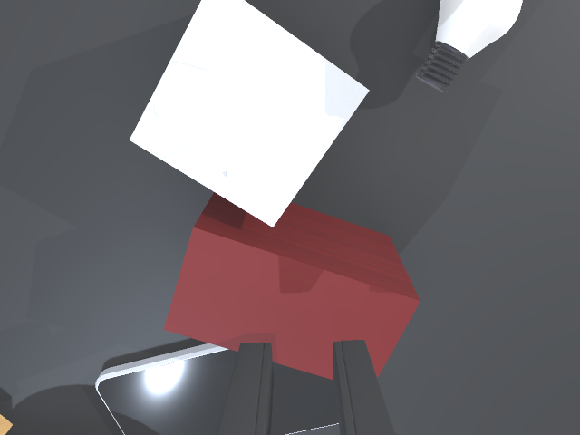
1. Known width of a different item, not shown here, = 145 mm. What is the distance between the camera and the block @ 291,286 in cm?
Around 14.8 centimeters.
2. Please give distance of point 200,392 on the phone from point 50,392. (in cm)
Around 9.1 centimeters.
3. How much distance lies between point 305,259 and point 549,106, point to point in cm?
Around 12.4 centimeters.
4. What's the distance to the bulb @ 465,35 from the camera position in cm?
Around 14.7 centimeters.
